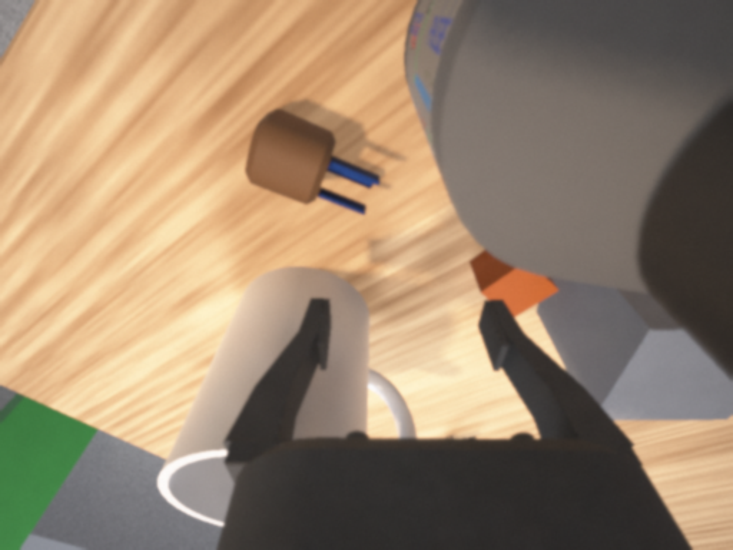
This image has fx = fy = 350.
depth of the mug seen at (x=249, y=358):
130 mm
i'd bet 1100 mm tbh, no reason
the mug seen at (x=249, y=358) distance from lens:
130 mm
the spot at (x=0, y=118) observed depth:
134 mm
